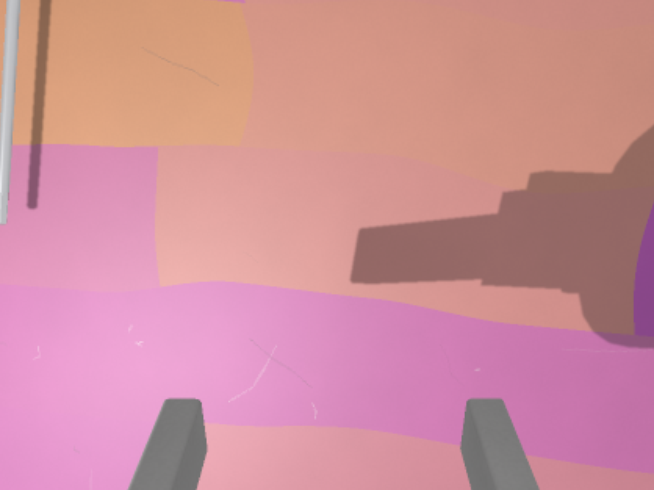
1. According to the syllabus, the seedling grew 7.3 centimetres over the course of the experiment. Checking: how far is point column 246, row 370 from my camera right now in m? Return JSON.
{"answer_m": 0.189}
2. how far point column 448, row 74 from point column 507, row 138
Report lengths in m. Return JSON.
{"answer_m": 0.027}
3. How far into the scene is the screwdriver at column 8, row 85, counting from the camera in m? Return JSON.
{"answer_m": 0.172}
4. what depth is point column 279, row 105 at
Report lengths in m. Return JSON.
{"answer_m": 0.178}
